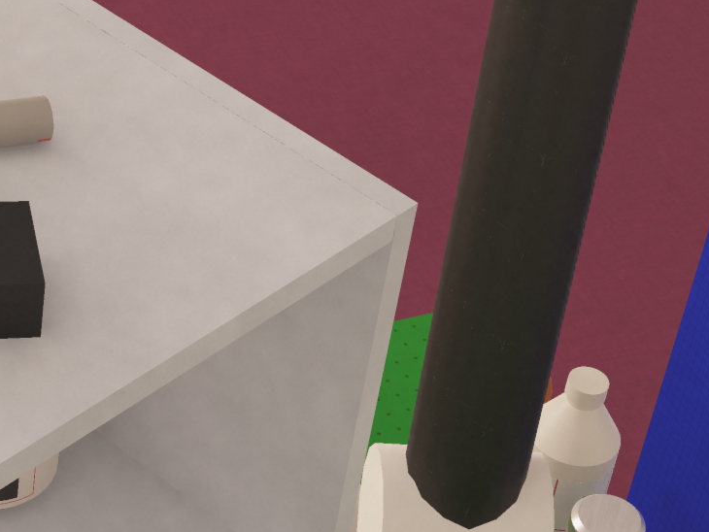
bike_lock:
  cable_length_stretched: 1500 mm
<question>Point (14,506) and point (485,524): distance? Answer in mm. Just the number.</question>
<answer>475</answer>
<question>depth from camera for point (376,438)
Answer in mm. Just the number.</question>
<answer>1858</answer>
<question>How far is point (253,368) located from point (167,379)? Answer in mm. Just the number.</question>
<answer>183</answer>
